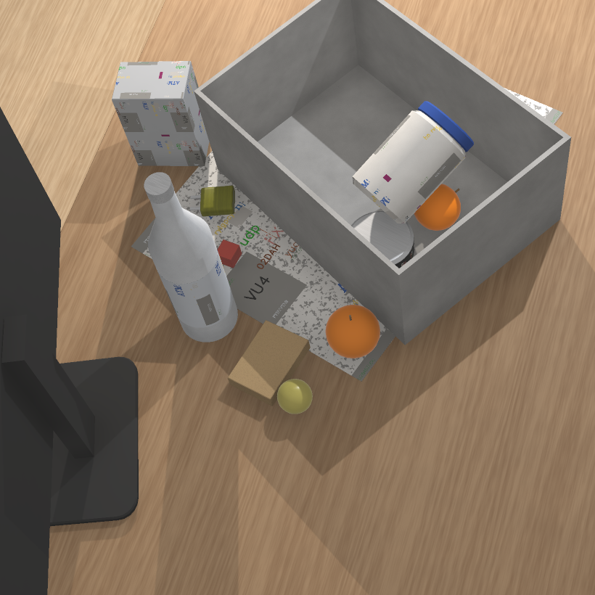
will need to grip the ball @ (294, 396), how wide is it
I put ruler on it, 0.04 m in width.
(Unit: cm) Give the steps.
Physical span = 4.0 cm (from the question)
There's nothing to calculate: the width is 4.0 cm.
